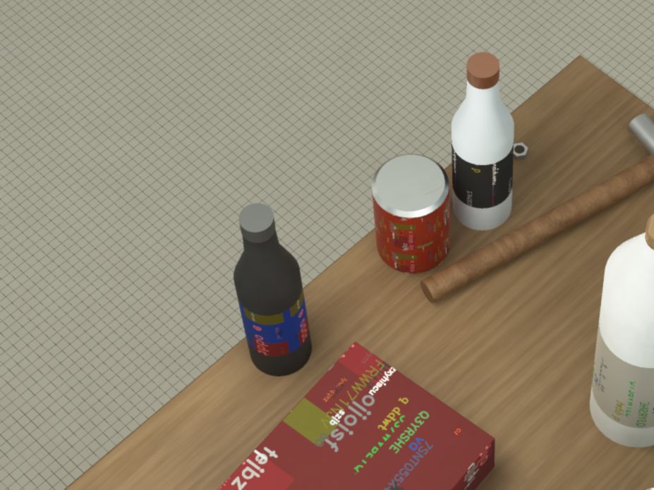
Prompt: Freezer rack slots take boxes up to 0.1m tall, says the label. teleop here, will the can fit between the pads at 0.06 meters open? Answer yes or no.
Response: No

